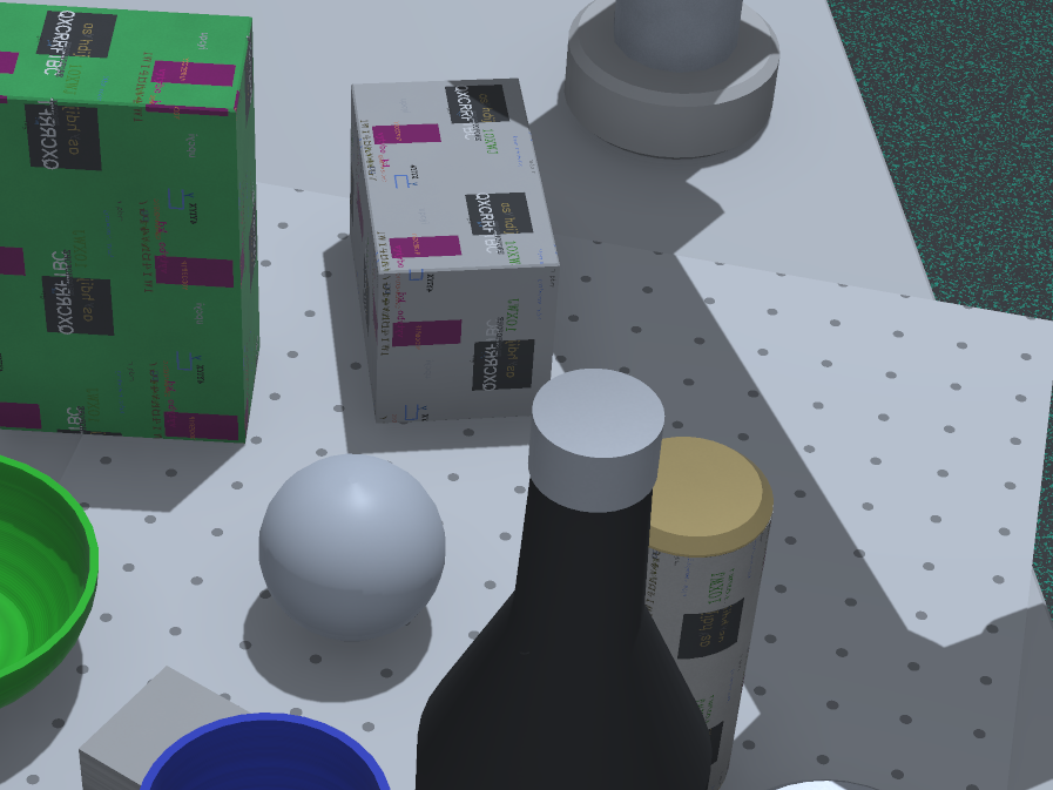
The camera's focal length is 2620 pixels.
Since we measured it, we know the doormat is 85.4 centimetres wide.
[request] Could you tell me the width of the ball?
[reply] The ball measures 6.5 centimetres across.
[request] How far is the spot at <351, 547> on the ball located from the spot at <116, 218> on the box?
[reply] As the crow flies, the spot at <351, 547> on the ball to the spot at <116, 218> on the box is 15.2 centimetres.
